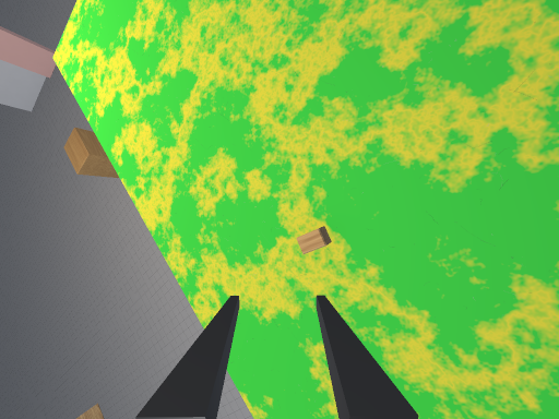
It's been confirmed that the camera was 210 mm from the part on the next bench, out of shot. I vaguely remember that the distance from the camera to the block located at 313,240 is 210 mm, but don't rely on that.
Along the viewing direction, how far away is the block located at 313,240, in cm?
23.7
